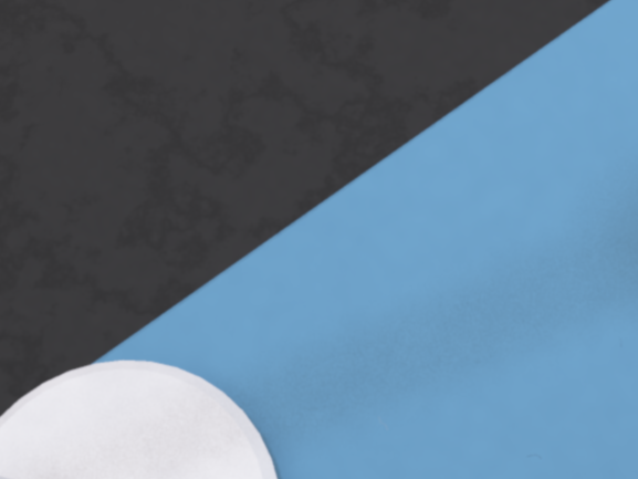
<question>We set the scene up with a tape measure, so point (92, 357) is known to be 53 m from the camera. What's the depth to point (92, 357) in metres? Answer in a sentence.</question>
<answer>I think there's been a mix-up: it looks like 1.318 m, not 53 m.</answer>
